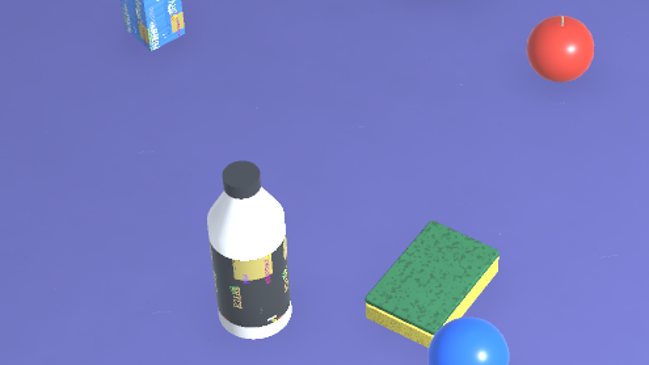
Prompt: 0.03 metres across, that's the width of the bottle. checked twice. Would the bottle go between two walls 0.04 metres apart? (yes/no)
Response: Yes

